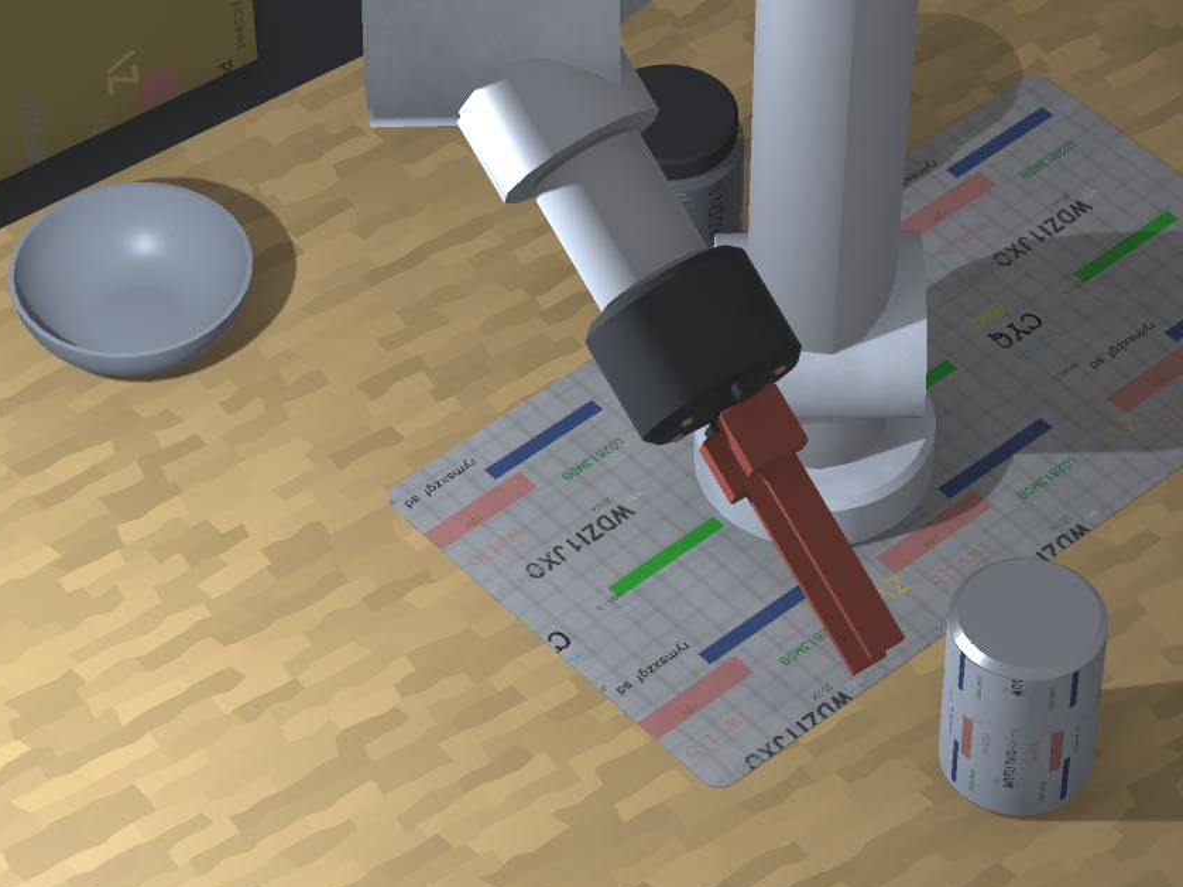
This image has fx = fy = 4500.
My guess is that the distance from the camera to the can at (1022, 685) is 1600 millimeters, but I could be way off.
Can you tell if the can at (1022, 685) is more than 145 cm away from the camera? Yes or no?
yes
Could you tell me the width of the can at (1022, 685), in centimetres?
approximately 7 cm
